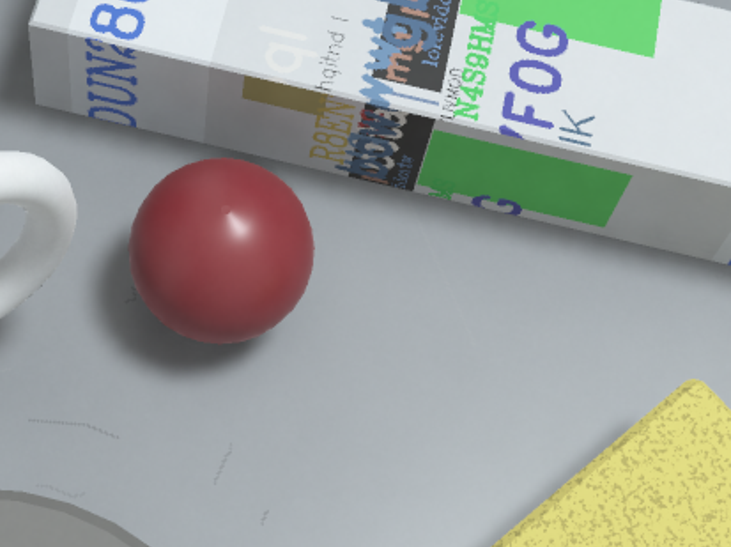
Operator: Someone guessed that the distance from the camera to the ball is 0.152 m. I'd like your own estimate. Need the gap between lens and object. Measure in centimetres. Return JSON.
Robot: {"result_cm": 36.1}
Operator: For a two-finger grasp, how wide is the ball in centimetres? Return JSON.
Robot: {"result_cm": 3.9}
